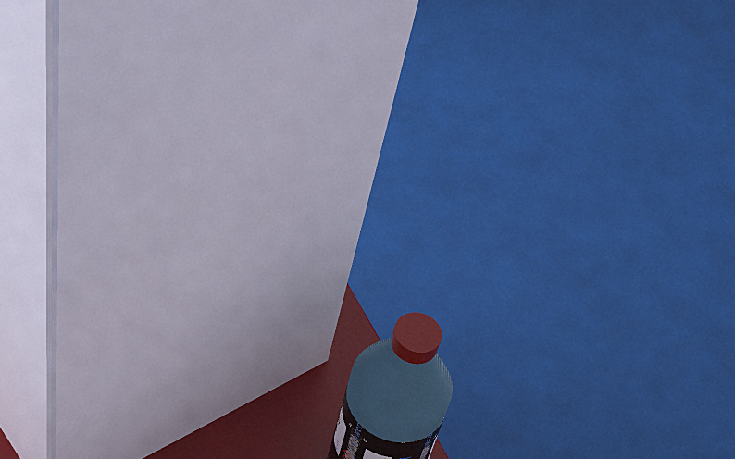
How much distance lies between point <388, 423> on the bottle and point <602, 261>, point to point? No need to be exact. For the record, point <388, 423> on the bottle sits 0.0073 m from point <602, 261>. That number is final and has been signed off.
That 0.0073 m doesn't fit this picture. I'd estimate 1.47 m.

